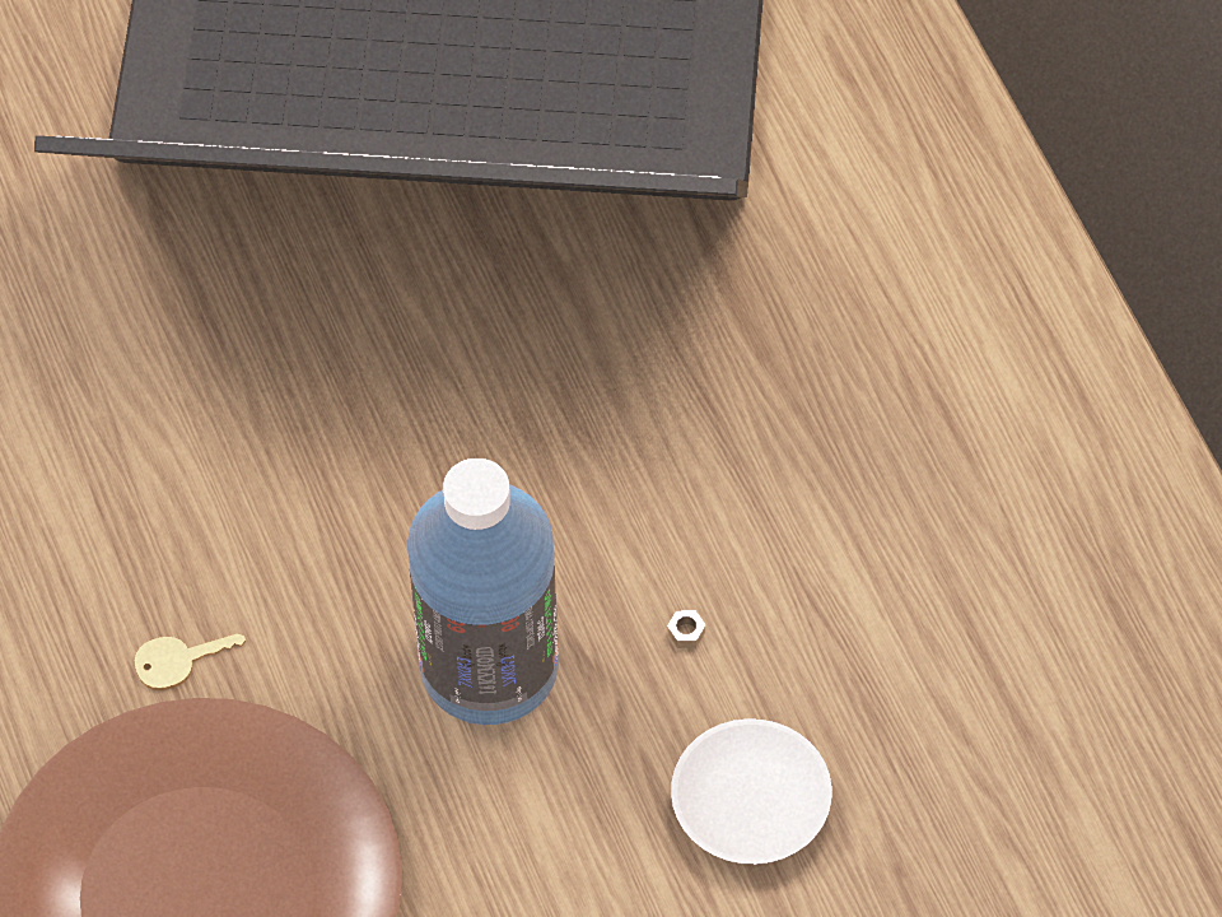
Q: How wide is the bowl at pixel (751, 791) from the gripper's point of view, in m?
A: roughly 0.08 metres
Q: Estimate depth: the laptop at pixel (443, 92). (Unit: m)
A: roughly 2.3 metres
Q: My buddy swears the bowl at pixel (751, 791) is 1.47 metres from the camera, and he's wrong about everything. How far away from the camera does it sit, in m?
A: roughly 2.1 metres
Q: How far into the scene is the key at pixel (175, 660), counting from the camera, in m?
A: roughly 2.14 metres
